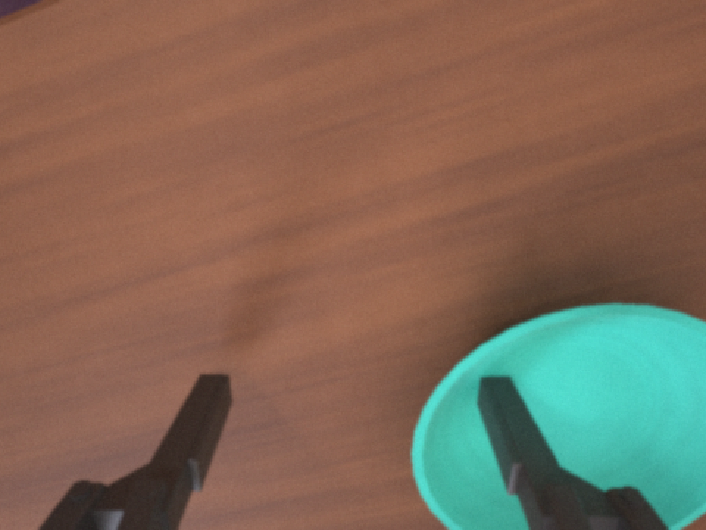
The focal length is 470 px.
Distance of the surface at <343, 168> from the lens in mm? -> 128 millimetres
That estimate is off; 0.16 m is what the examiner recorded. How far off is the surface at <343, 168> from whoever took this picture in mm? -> 160 millimetres
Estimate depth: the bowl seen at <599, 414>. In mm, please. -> 196 millimetres
